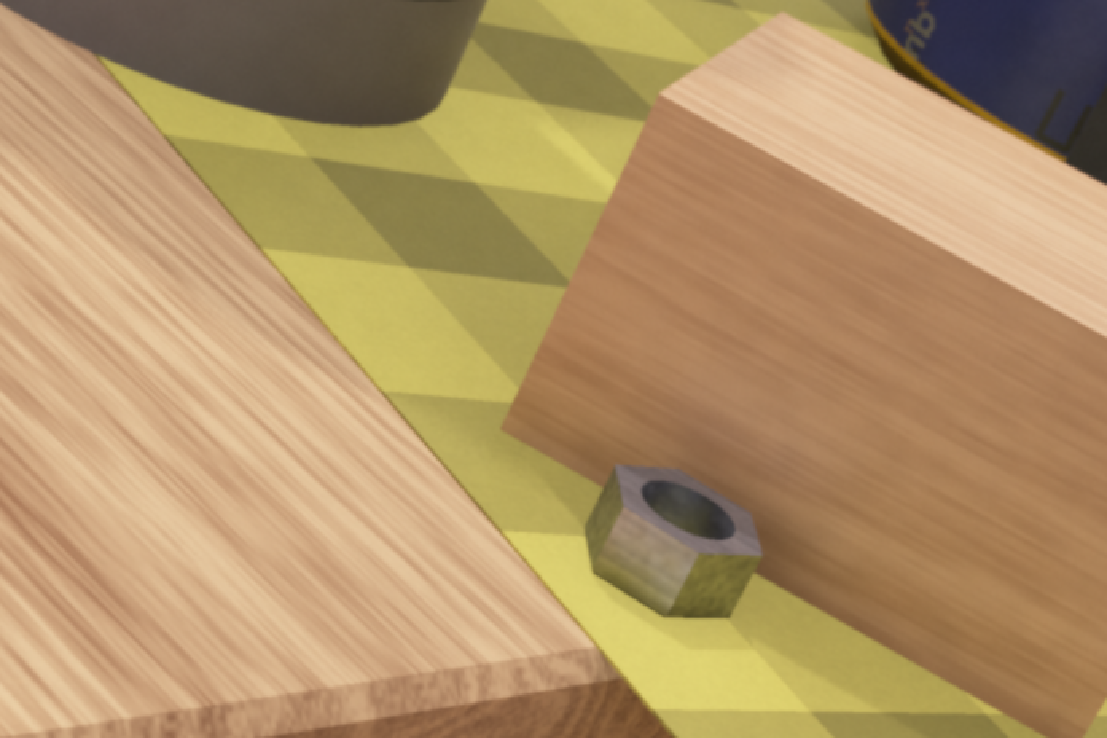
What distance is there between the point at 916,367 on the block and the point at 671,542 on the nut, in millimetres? 27
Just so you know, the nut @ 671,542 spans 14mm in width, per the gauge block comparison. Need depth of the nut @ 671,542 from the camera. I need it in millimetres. 244
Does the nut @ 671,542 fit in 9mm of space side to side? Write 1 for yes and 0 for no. 0
